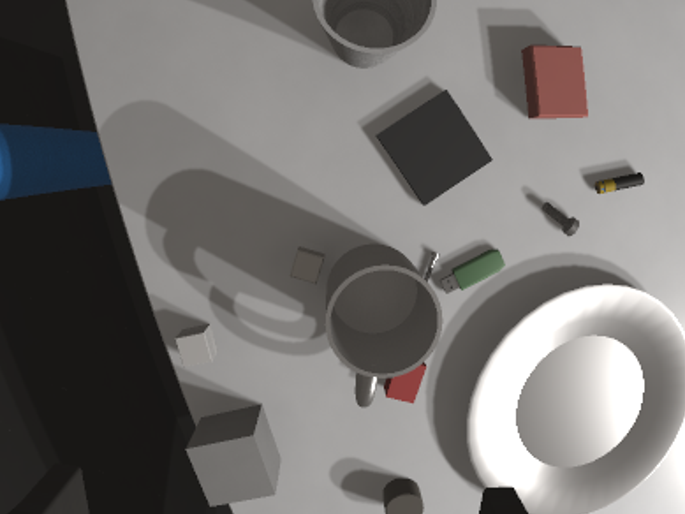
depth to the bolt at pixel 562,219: 40.4 cm
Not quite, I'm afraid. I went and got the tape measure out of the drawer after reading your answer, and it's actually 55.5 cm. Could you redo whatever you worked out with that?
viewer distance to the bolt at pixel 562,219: 55.5 cm
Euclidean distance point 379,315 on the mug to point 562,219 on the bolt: 22.6 cm
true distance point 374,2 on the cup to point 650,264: 42.9 cm
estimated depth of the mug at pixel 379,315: 57.8 cm
